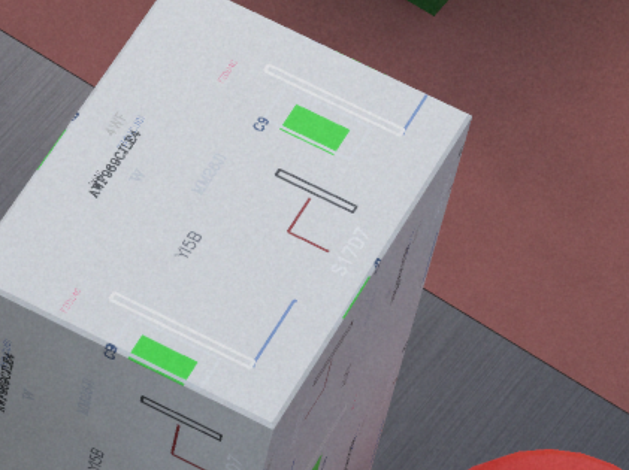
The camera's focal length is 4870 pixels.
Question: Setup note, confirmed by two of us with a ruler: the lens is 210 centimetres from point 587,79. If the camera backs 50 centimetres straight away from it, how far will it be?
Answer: 260 centimetres

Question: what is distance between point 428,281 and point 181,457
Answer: Approx. 115.6 centimetres

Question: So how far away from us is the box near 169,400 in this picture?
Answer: Approx. 85.5 centimetres

